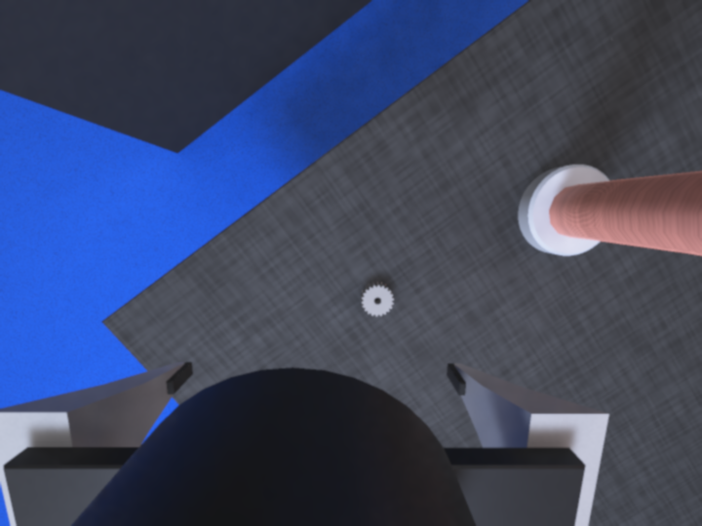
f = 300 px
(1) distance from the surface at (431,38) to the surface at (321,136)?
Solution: Approximately 411 mm.
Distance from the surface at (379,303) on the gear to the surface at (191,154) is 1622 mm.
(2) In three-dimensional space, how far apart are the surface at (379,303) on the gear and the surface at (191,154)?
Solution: 1622 mm.
